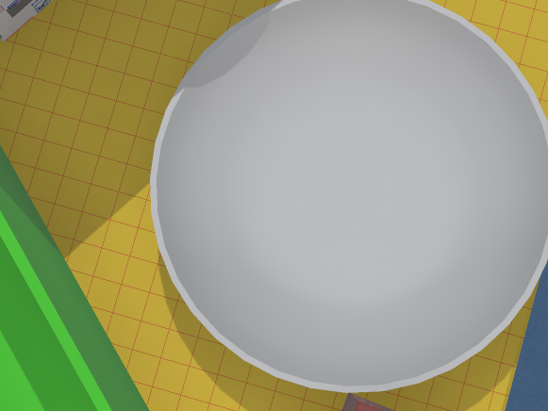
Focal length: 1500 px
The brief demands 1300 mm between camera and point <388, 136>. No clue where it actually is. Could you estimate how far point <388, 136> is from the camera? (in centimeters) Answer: Point <388, 136> sits about 73.4 cm away.
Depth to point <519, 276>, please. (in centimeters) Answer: Around 69.6 cm.
